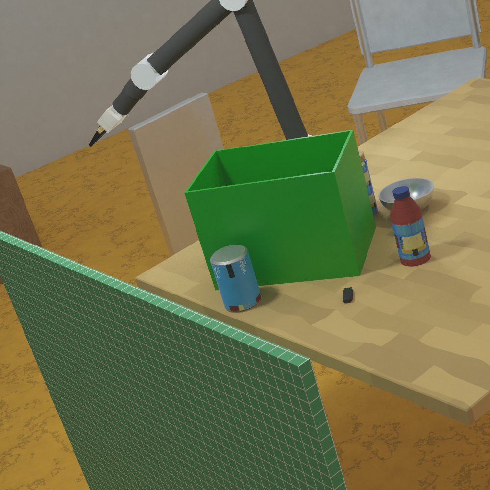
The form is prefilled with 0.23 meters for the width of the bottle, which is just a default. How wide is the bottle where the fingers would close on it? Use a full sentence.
The span of the bottle from edge to edge is 0.06 meters.
